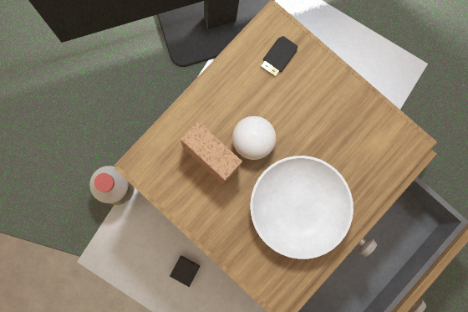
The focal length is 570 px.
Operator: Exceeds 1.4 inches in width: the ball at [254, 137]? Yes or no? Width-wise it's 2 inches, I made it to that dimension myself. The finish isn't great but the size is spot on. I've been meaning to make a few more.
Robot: yes
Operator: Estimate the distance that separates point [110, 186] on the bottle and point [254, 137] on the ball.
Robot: 11.9 inches
